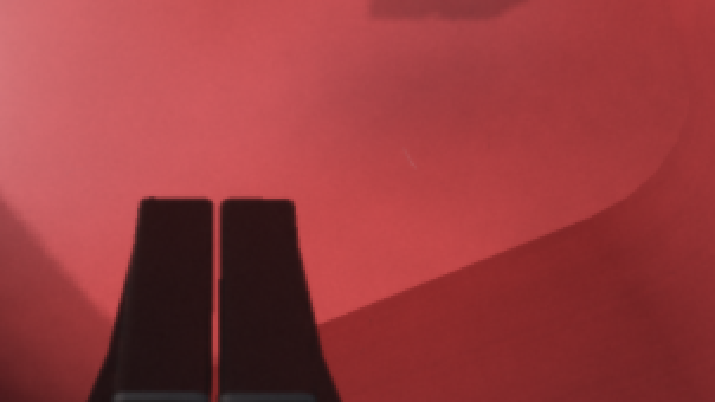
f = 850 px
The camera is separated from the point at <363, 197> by 181 mm.
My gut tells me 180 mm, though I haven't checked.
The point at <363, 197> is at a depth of 181 mm.
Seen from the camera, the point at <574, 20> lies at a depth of 163 mm.
